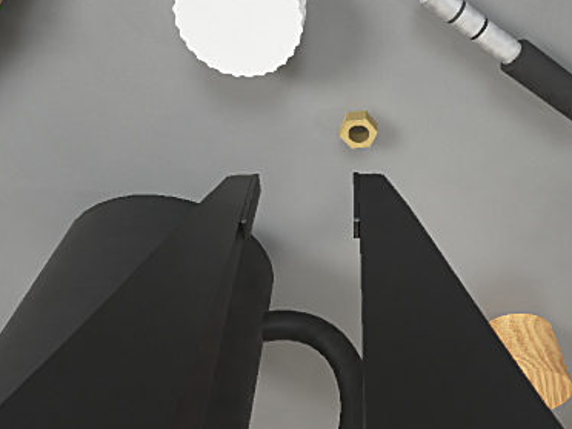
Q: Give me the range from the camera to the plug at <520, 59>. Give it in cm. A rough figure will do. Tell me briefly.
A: Close to 12 centimeters.
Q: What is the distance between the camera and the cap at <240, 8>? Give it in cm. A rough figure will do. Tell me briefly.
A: Close to 11 centimeters.
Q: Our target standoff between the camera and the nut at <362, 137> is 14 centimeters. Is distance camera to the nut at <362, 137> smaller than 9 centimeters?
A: No.
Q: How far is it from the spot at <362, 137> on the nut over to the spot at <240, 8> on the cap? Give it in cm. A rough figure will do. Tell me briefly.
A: Straight line: 5 centimeters.
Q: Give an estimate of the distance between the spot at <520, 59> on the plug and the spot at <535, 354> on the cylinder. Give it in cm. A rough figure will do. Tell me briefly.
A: Around 12 centimeters.
